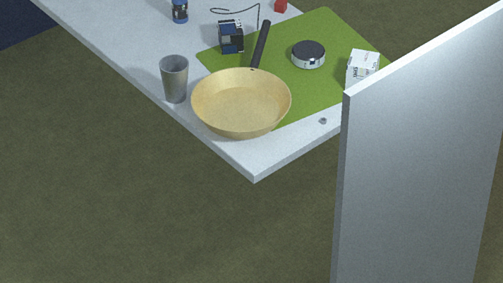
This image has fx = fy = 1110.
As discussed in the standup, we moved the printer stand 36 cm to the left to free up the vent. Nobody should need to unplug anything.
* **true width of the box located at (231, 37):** 6 cm.
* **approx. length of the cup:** 12 cm.
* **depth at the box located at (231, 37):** 280 cm.
